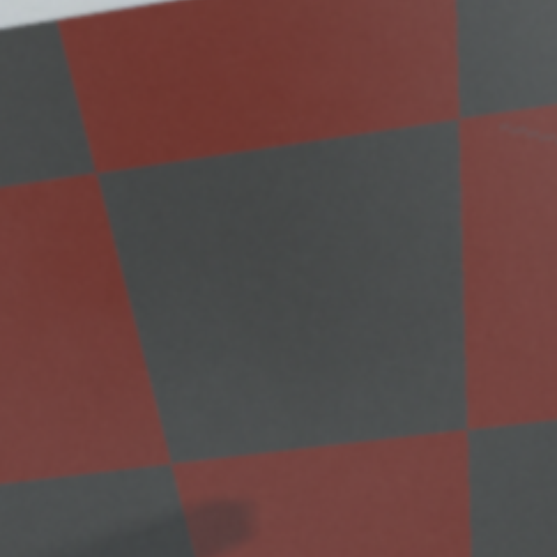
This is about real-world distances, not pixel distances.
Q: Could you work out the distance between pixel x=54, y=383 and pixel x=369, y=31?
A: 6 centimetres
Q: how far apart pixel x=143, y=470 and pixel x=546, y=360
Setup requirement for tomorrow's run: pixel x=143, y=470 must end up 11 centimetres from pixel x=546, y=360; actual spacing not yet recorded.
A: 6 centimetres
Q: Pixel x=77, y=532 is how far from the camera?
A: 12 centimetres
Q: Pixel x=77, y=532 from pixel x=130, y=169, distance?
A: 6 centimetres
